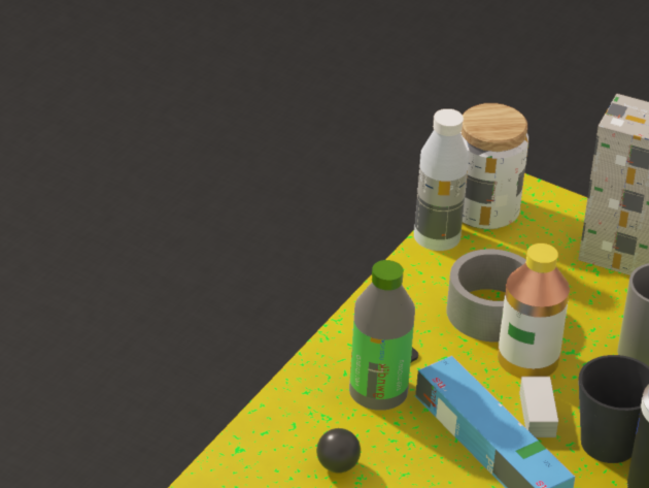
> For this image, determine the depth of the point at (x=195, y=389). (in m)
3.15
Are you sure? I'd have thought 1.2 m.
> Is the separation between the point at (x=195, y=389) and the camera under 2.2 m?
no
